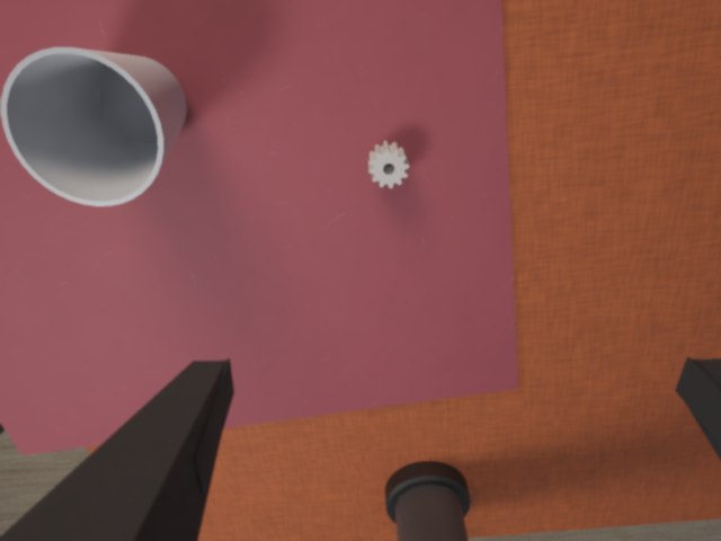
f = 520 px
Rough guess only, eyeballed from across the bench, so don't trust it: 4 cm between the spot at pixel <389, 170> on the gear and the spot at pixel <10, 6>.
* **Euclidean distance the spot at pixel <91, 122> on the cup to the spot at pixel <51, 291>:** 17 cm
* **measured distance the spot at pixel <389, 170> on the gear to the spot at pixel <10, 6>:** 28 cm
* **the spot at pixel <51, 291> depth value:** 45 cm
